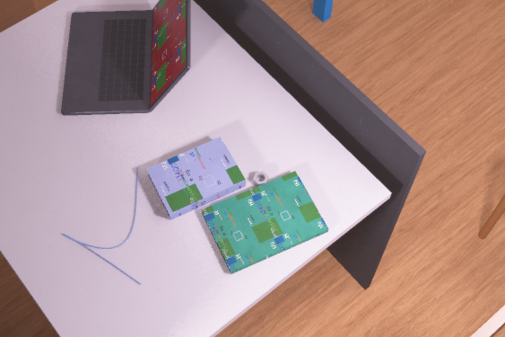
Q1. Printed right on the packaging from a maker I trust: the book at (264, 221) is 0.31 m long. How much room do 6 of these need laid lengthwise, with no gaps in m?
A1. 1.86

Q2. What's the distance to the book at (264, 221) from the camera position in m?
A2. 2.08

